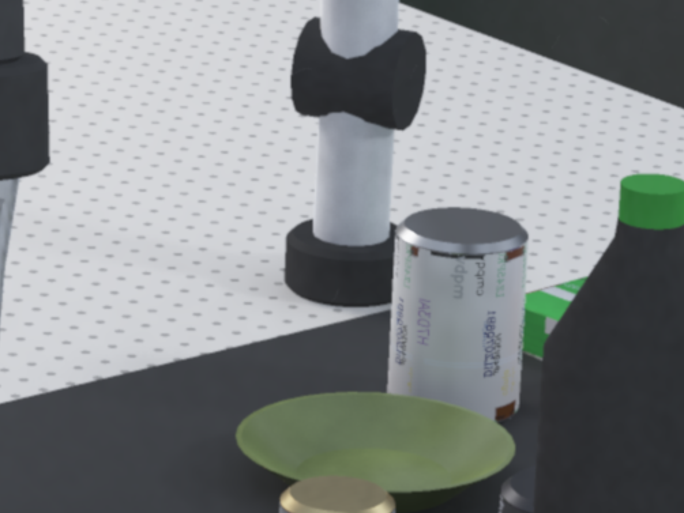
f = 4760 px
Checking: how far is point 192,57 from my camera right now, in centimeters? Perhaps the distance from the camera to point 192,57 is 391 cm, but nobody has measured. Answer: 334
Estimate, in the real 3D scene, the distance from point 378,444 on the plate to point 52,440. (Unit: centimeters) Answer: 18
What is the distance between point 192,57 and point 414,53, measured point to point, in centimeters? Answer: 53
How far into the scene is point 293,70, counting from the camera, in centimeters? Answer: 282
